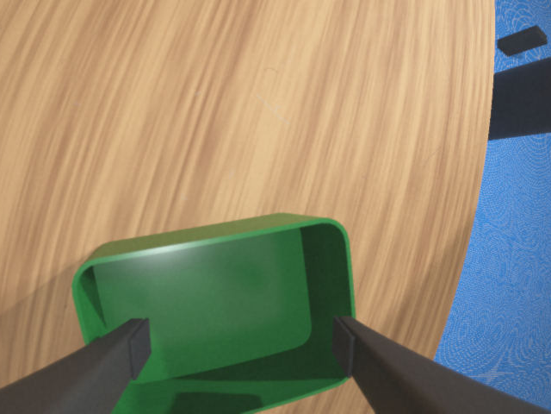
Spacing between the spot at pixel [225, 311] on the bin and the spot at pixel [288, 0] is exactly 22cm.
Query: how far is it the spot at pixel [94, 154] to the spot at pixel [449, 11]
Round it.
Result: about 33cm
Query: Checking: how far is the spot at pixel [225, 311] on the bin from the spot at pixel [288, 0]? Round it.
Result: 22cm
